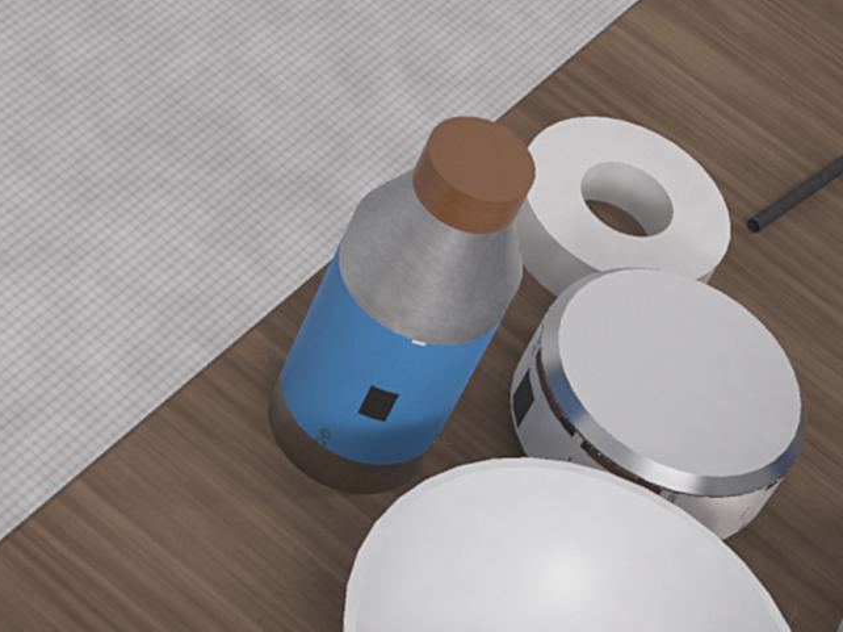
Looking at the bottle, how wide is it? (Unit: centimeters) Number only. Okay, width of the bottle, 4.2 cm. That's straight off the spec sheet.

4.2

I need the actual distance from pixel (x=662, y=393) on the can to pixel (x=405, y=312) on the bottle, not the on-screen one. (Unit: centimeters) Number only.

9.5

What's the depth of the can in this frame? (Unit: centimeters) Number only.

66.6

